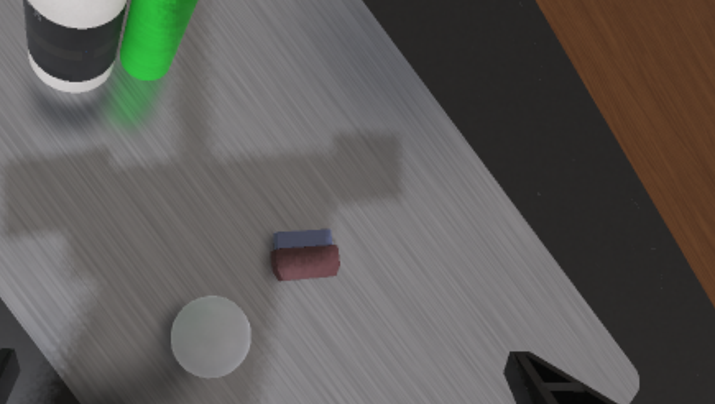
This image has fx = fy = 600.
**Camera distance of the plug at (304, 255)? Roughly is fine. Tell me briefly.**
It's roughly 34 centimetres from the lens.

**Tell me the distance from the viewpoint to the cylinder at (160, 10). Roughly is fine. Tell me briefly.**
Roughly 26 centimetres from the viewpoint.

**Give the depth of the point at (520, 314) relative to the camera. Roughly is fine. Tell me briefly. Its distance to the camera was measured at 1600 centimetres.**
That 1600 centimetres doesn't fit this picture. I'd estimate 41 centimetres.

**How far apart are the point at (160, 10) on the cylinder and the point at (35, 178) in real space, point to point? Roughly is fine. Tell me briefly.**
Estimated: 11 centimetres.

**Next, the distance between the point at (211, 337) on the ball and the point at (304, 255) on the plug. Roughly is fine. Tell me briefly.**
I get 8 centimetres.

